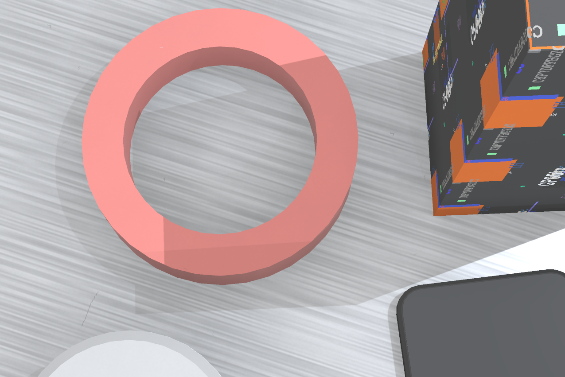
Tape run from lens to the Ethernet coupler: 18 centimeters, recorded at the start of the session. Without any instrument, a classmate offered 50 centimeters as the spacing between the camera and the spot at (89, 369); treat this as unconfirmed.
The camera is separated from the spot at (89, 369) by 48.3 centimeters.
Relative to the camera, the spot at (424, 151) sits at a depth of 53.7 centimeters.
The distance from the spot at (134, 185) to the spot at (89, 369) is 8.5 centimeters.
